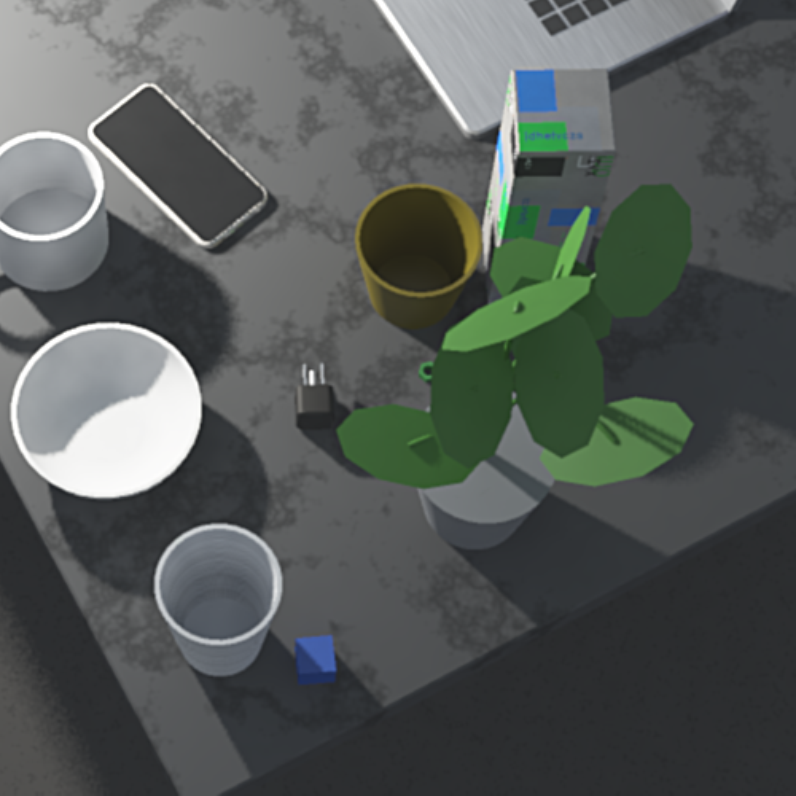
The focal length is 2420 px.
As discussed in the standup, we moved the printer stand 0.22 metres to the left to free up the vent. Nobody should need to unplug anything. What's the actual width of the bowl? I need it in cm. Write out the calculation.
Depth ~ 173.8 cm
Edge pixels: (13, 410), (199, 410)
Size in the image = 199 - 13 = 186 px
True size = depth * size in the image / focal length = 173.8 * 186 / 2420 = 13.4 cm
